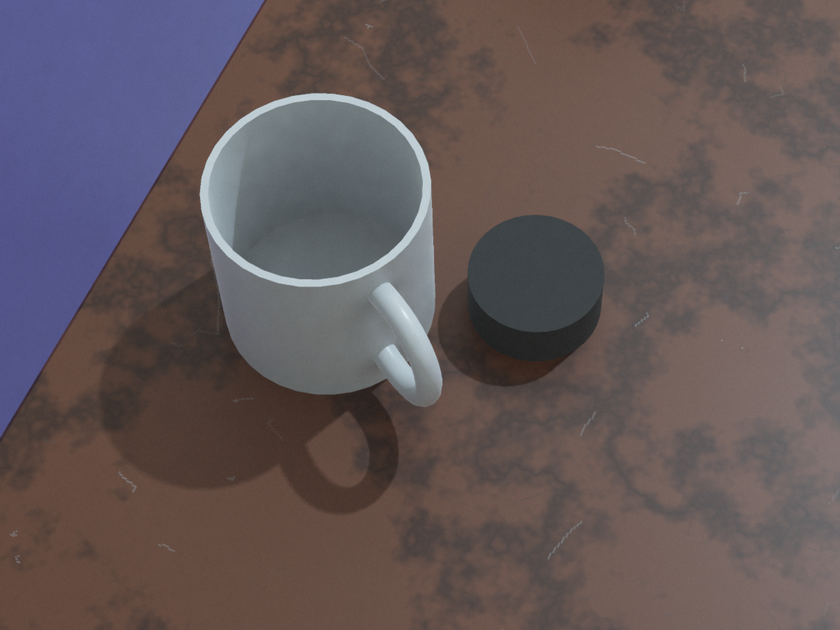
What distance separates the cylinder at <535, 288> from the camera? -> Around 78.1 cm
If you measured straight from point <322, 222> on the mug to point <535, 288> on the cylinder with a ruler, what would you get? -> Around 9.8 cm
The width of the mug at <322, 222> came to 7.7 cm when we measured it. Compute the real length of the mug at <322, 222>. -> Around 11.1 cm
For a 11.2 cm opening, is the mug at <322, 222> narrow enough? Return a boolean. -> True
